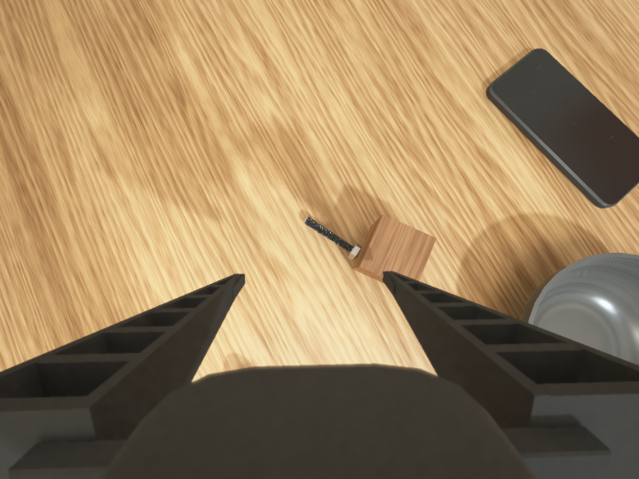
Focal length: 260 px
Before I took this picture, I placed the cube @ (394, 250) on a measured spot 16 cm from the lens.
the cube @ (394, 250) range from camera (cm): 16
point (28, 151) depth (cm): 21
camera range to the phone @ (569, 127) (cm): 20
